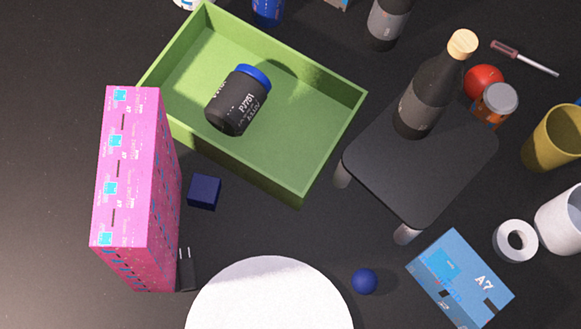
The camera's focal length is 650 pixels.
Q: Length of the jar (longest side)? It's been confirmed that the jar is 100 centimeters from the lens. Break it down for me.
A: Distance from the camera = 100.0 cm (your figure)
Endpoints: (217, 129), (258, 70)
Apparent size = √((258 − 217)² + (129 − 70)²) = 72 px
Physical size = distance from the camera × apparent size ÷ focal length = 100.0 × 72 ÷ 650 = 11.1 cm
